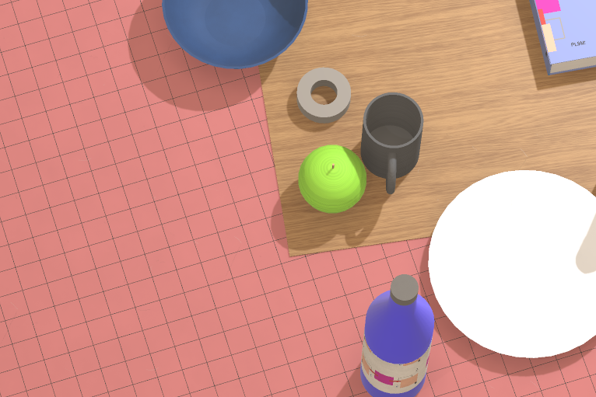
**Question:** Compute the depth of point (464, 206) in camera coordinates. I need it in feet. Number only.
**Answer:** 12.9

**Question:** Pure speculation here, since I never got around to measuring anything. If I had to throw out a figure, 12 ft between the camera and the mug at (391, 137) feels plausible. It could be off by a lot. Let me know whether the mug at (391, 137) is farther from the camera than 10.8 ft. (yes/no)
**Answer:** Yes.

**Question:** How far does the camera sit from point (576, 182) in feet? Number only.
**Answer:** 13

